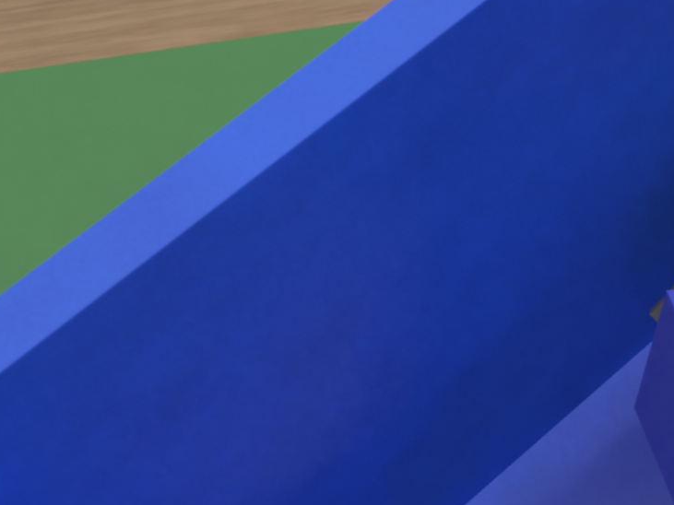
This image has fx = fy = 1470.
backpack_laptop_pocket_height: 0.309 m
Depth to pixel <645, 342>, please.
0.439 m
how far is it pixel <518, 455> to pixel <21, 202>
0.193 m
